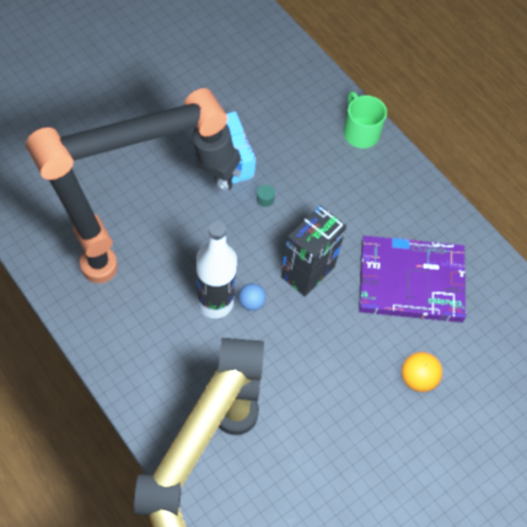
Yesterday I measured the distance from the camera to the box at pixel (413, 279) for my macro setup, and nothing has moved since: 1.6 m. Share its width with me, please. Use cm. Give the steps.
Depth = 160.0 cm (from the question)
Endpoints: (360, 274), (464, 284)
Apparent size = √((464 − 360)² + (284 − 274)²) = 104 px
Focal length ≈ 920 px
Actual size = depth × apparent size / focal length = 160.0 × 104 / 920 = 18.1 cm
